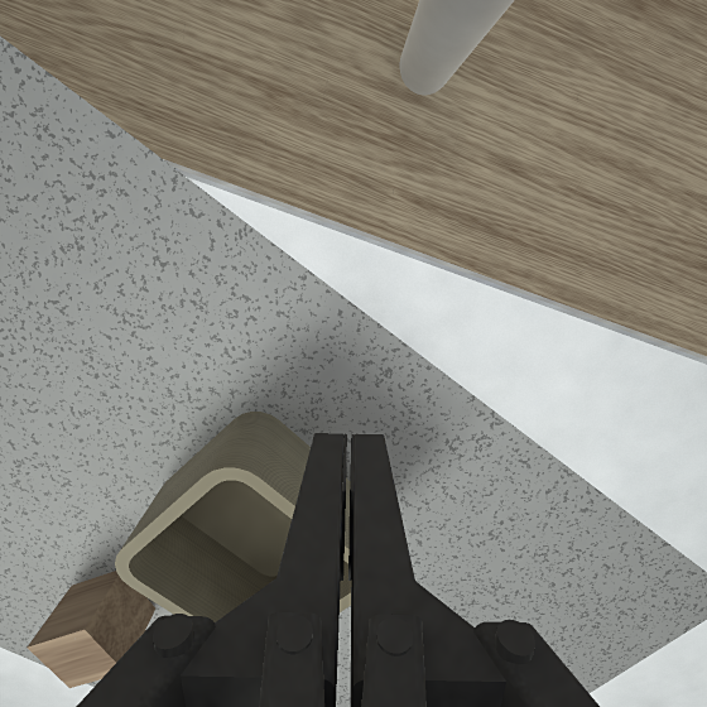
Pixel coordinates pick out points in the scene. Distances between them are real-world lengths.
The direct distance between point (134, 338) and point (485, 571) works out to 10.8 inches.
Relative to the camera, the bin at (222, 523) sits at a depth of 10.6 inches.
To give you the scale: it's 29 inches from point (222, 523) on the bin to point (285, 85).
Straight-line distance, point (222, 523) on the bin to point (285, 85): 29 inches.
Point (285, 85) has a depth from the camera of 28.4 inches.
